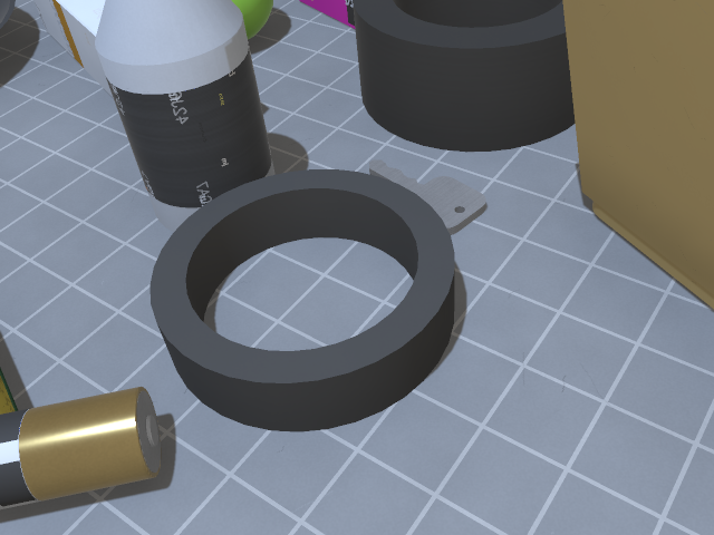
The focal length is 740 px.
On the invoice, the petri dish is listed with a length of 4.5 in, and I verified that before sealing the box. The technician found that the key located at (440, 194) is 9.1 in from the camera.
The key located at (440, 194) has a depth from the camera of 9.1 in.
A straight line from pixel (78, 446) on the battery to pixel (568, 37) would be 5.8 in long.
